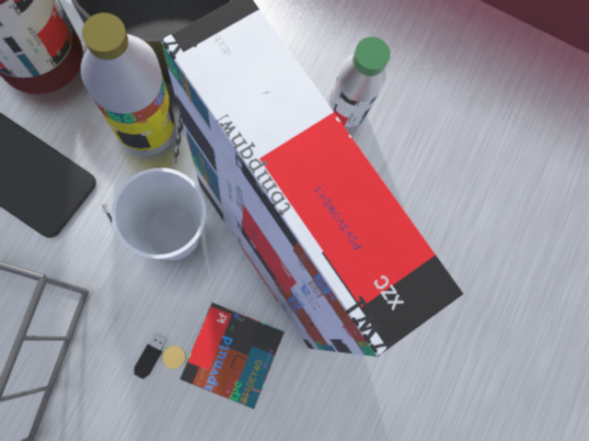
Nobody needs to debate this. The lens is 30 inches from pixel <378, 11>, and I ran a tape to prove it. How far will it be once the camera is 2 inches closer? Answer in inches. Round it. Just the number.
28
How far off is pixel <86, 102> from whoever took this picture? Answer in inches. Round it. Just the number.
28
